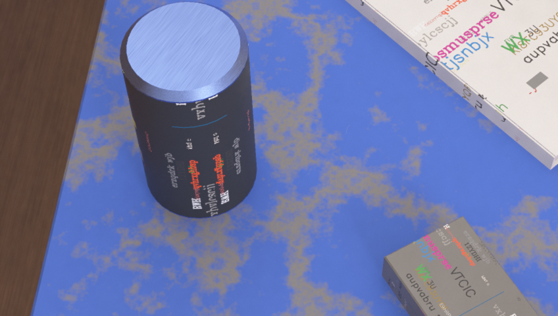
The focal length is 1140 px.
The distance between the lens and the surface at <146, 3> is 75.6 cm.
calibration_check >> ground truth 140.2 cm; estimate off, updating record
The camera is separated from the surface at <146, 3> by 140.2 cm.
